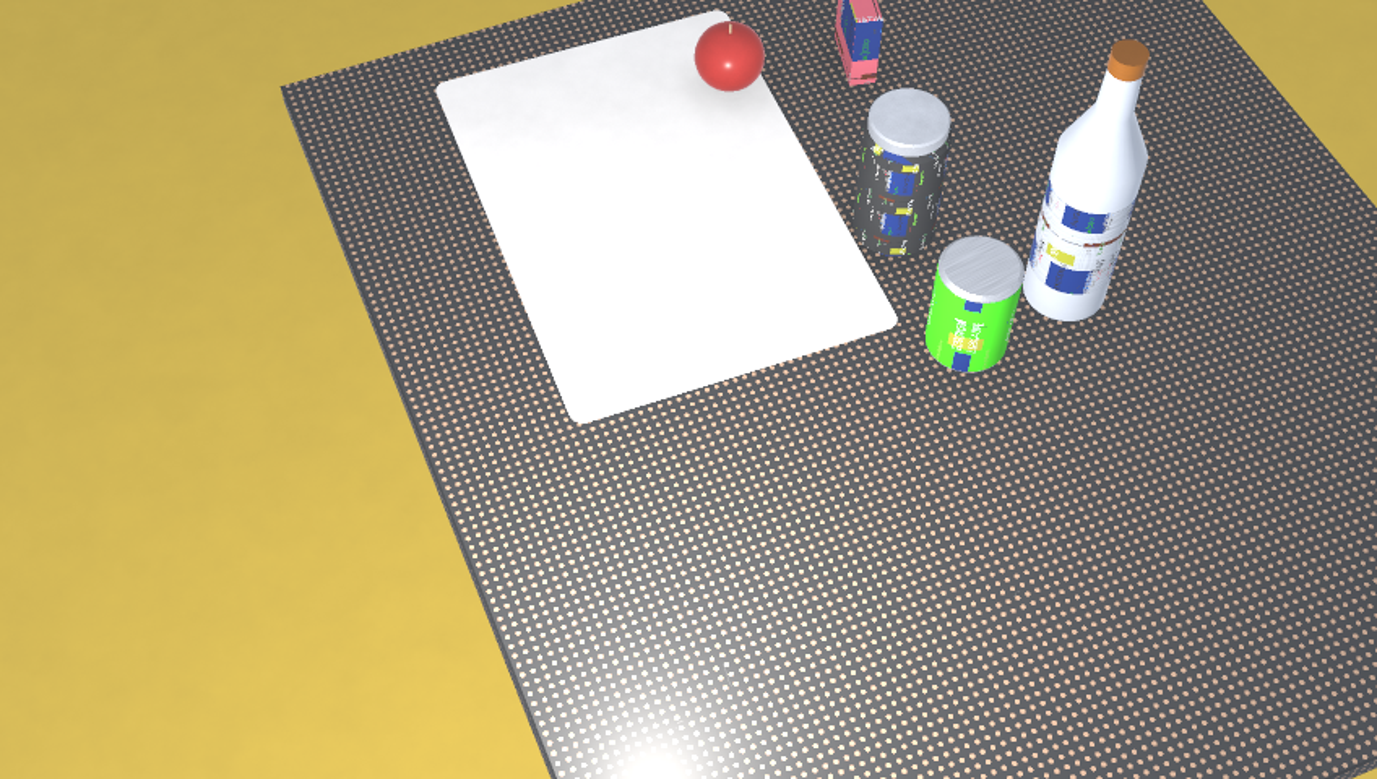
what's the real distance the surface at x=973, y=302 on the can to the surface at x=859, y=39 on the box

approximately 0.37 metres

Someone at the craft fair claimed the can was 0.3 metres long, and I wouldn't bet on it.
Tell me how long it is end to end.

approximately 0.12 metres

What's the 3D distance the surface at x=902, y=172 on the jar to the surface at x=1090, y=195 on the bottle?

approximately 0.17 metres

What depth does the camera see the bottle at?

approximately 1.49 metres

